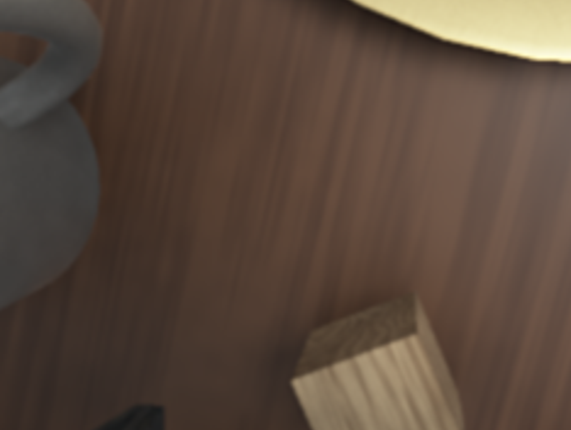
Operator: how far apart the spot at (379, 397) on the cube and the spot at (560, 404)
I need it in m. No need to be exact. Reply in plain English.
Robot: The distance is about 0.06 meters.
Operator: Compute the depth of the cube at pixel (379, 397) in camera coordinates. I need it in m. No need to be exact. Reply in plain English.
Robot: Roughly 0.14 meters from the viewpoint.
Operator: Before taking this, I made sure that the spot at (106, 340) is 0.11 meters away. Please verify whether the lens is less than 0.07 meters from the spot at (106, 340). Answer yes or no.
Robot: no
